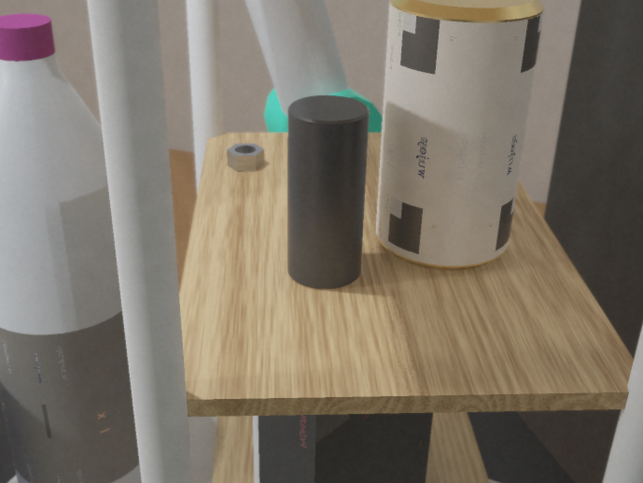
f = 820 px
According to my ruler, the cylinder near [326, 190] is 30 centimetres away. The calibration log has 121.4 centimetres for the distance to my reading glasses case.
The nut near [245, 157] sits 41.5 centimetres from the camera.
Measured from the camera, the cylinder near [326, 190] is 30 centimetres away.
